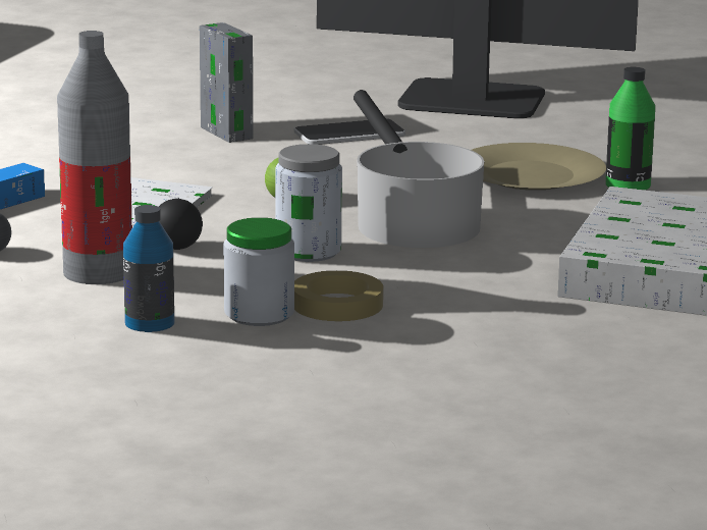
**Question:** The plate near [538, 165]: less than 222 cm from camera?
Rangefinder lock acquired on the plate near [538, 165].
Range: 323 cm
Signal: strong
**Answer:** No.

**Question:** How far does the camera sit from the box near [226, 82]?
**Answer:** 330 cm from the camera.

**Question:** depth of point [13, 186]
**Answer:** 303 cm.

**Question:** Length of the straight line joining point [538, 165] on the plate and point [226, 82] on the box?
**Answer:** Straight line: 48 cm.

